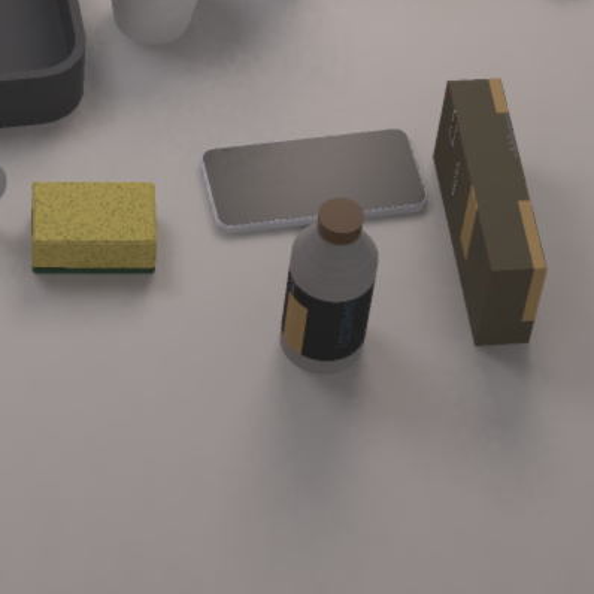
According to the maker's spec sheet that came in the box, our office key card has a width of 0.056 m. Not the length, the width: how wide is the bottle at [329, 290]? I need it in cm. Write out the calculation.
Depth ≈ 196.3 cm
Opposite edges: (288, 278), (372, 292)
Size in pixels = sqrt((372 - 288)^2 + (292 - 278)^2) = 85 px
Focal length ≈ 2950 px
Real size = depth * size in pixels / focal length = 196.3 * 85 / 2950 = 5.7 cm
